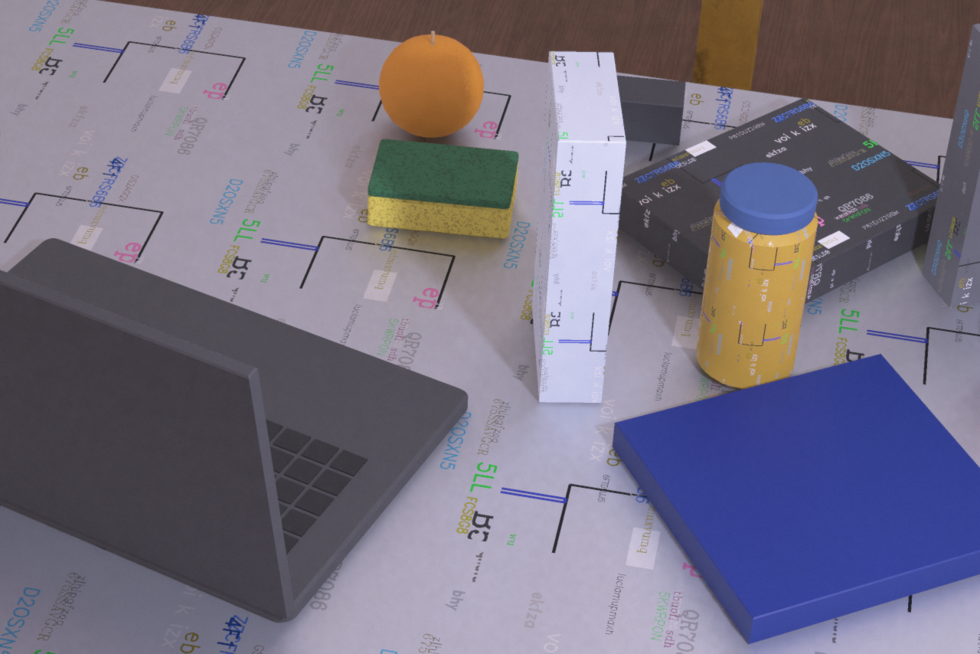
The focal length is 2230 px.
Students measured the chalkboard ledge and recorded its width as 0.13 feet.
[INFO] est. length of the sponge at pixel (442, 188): 0.3 feet
